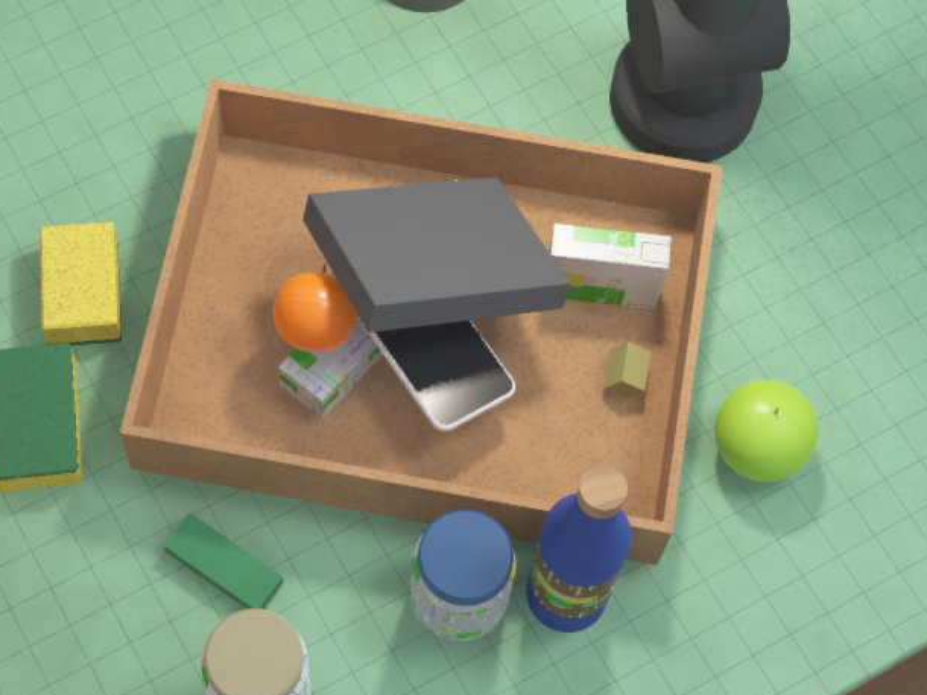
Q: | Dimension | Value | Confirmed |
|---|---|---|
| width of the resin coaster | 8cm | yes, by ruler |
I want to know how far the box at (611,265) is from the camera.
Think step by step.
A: Actual span ≈ 8.3 cm
Opposite edges: (555, 261), (665, 273)
Span in pixels = √((665 - 555)² + (273 - 261)²) = 111 px
Focal length ≈ 1980 px
Distance from the camera = focal length × actual span / span in pixels = 1980 × 8.3 / 111 = 148.1 cm
